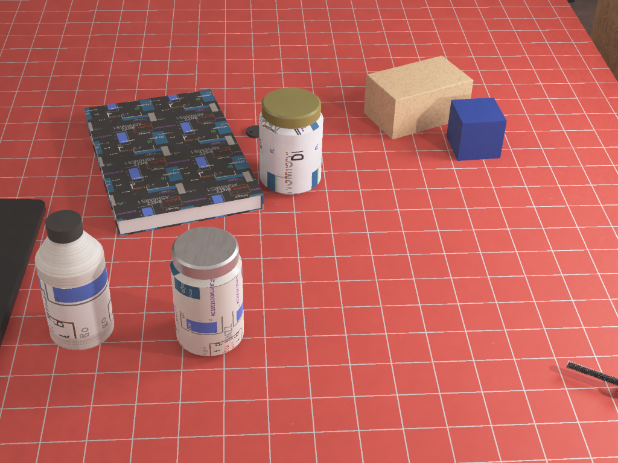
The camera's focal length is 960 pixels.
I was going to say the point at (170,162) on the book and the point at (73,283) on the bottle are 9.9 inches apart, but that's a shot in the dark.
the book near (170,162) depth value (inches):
42
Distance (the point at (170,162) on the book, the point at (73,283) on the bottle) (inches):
11
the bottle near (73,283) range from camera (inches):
32.3
